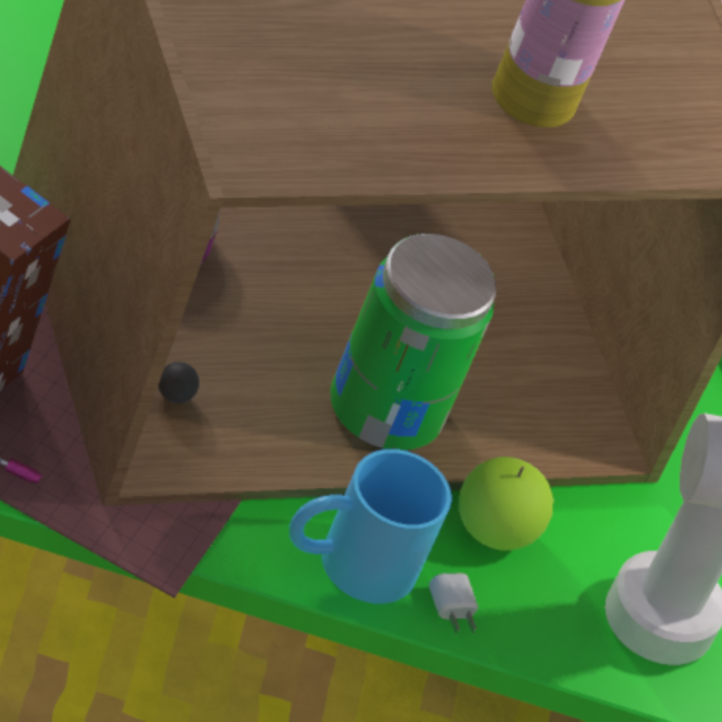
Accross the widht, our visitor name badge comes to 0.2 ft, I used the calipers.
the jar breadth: 0.3 ft.
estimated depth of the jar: 8.8 ft.
